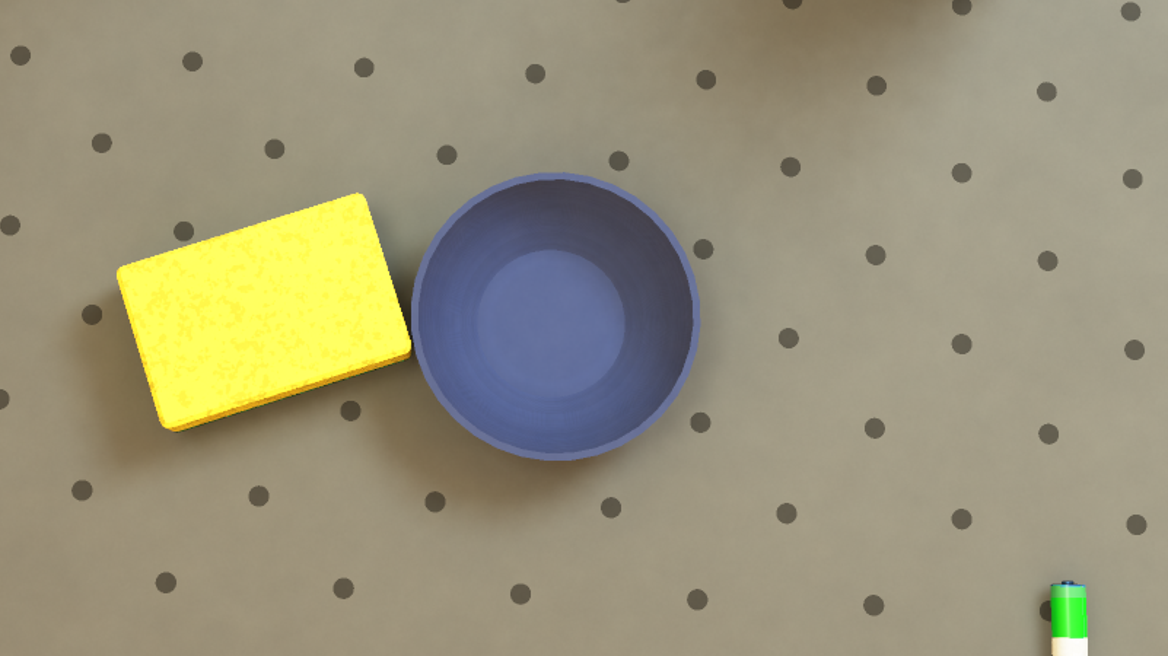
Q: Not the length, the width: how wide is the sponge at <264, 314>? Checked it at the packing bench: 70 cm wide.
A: I think there's been a mix-up: it looks like 70 millimetres, not 70 cm.
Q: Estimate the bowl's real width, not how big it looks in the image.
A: Approximately 118 millimetres
